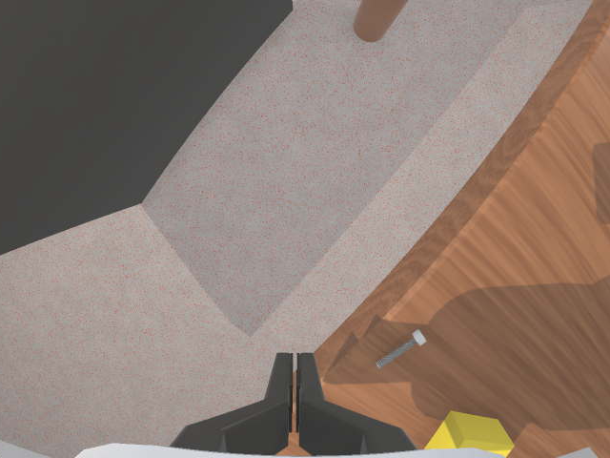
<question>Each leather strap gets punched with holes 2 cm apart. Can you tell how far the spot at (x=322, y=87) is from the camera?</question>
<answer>93.6 cm</answer>
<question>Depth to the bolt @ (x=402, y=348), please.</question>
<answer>13.2 cm</answer>
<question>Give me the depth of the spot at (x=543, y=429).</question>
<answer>14.7 cm</answer>
